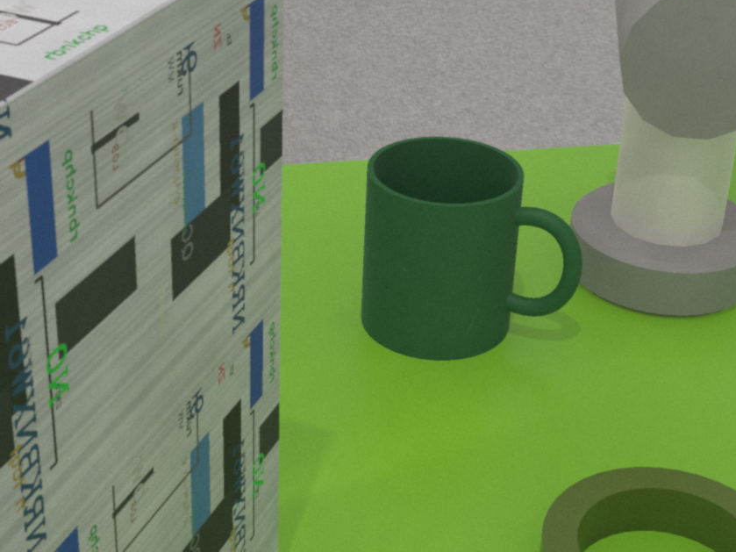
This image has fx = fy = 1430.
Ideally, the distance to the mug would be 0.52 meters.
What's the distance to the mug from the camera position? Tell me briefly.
0.715 meters.
